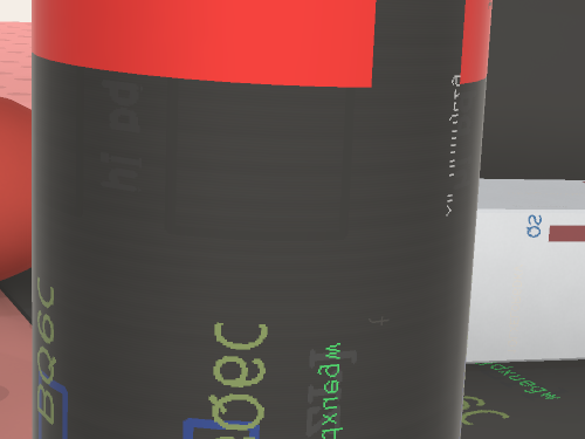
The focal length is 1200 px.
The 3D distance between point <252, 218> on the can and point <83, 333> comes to 1.2 inches.
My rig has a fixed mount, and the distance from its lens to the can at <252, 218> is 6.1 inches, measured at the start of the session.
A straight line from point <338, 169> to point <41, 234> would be 1.8 inches long.
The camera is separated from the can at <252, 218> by 6.1 inches.
